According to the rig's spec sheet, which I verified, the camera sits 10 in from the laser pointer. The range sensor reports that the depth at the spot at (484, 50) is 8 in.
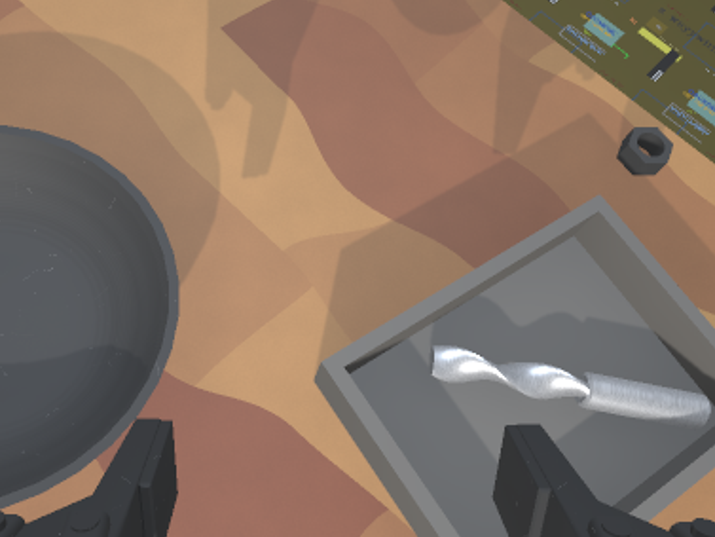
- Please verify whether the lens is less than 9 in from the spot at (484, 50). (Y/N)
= Y
